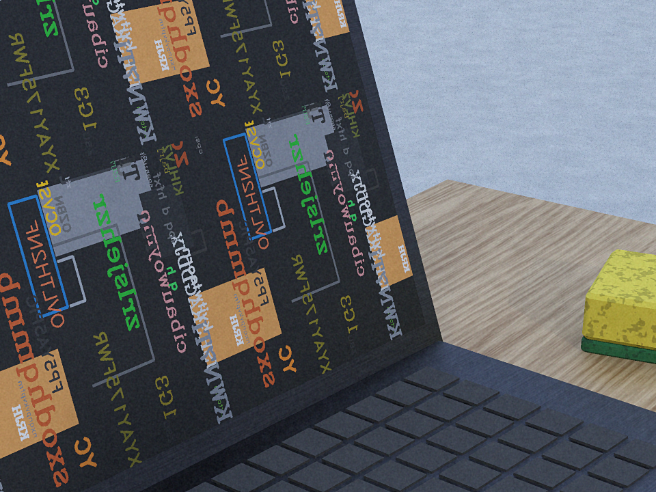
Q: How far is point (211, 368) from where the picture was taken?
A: That's 58.3 cm.
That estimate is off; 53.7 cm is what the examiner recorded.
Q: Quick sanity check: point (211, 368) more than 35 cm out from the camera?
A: Yes.
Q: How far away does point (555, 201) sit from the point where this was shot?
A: The camera is 268.6 cm from point (555, 201).
